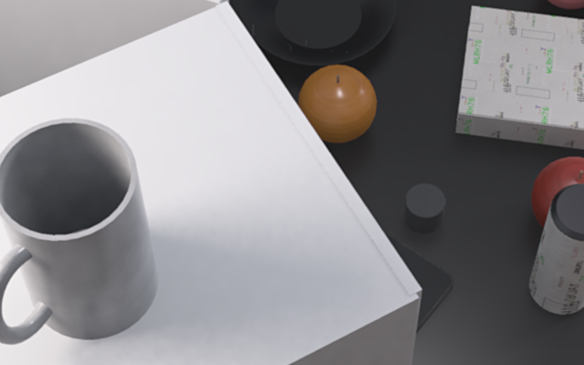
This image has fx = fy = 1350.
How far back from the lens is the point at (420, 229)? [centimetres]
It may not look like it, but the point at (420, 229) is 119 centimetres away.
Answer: 119
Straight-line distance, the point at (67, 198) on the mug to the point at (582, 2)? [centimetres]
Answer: 68.6
